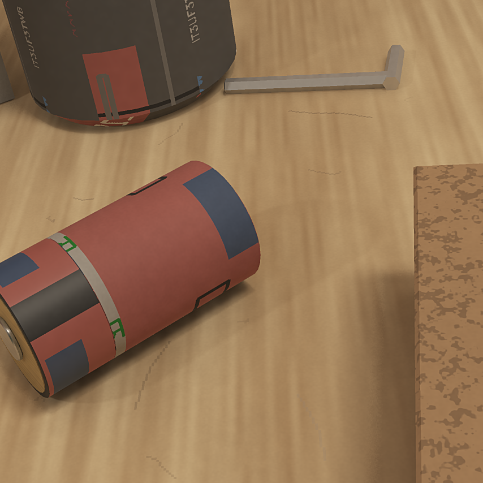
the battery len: 65 millimetres.
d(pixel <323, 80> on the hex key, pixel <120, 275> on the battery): 132 millimetres.
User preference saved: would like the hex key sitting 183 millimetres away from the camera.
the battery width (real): 32 millimetres.
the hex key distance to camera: 298 millimetres.
